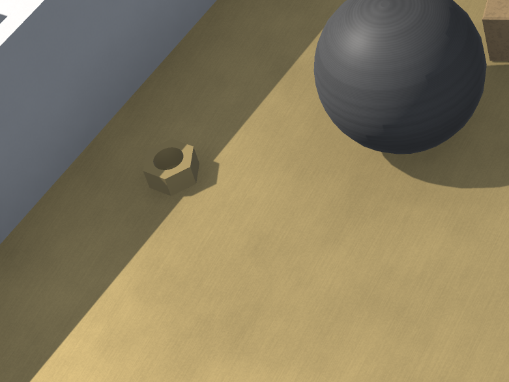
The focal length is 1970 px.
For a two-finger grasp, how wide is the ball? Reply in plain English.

Somewhere near 6.5 centimeters.

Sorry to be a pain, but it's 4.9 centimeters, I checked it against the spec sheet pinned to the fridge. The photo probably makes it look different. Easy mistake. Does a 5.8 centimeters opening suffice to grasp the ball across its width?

yes

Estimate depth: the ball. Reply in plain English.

It's 54.6 centimeters away.

